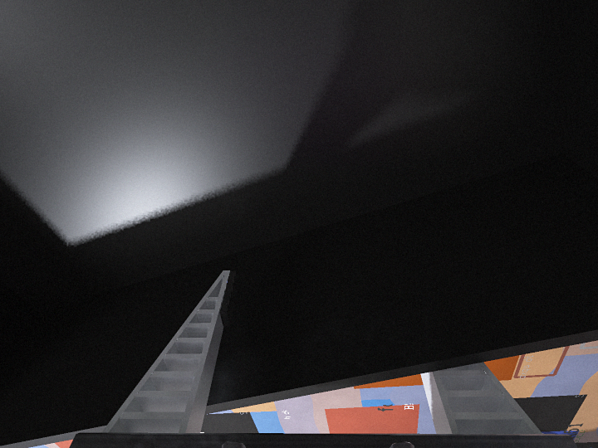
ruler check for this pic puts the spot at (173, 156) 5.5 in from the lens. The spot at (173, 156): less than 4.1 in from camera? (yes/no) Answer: No.
